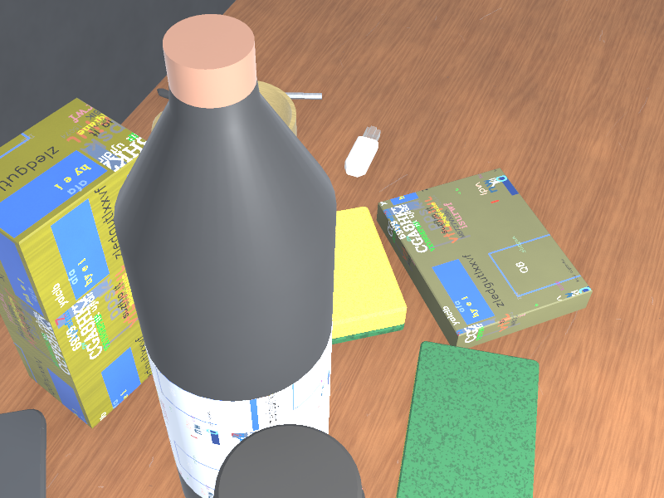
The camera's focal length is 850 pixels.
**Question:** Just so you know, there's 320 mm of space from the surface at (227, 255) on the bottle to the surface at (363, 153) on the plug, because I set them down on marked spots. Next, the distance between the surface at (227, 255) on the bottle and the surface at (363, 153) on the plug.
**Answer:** I get 320 mm.

